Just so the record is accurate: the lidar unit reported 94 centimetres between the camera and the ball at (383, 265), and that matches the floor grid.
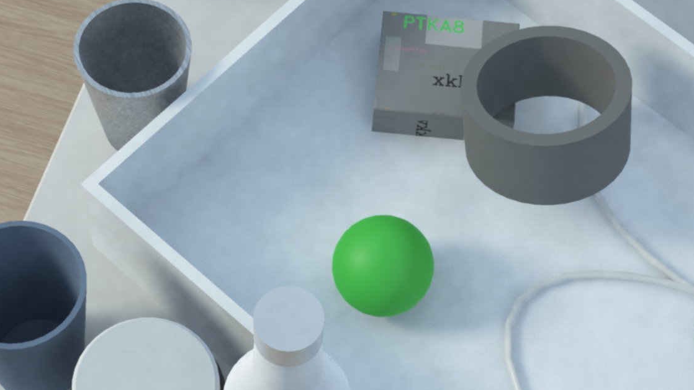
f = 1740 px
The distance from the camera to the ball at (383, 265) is 94 centimetres.
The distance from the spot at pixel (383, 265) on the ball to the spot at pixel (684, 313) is 18.3 centimetres.
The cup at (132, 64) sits 102.3 centimetres from the camera.
